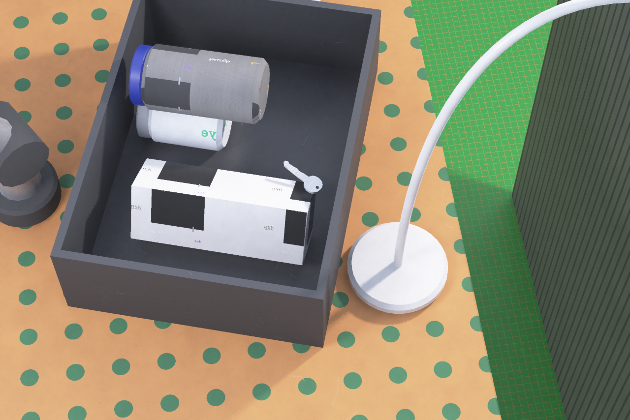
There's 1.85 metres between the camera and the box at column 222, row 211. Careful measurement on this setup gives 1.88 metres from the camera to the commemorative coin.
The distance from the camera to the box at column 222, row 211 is 1.85 metres.
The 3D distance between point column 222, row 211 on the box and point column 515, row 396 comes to 1.39 metres.
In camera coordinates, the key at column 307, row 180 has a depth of 1.88 metres.
